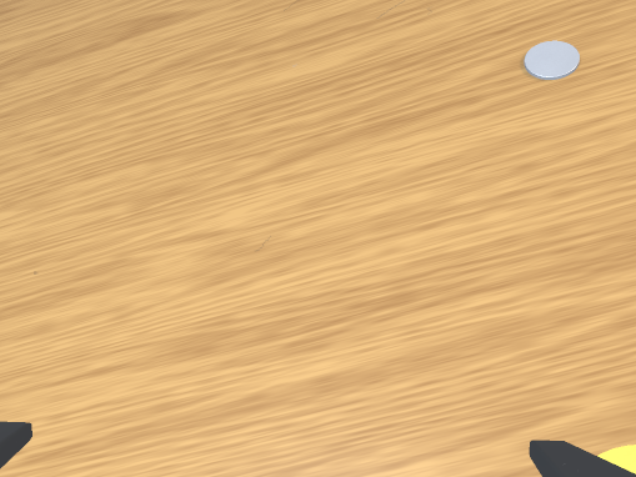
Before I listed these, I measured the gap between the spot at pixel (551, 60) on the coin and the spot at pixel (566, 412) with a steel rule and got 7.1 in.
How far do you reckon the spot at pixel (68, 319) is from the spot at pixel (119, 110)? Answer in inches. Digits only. 5.4
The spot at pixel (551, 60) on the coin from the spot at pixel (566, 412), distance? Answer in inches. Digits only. 7.1
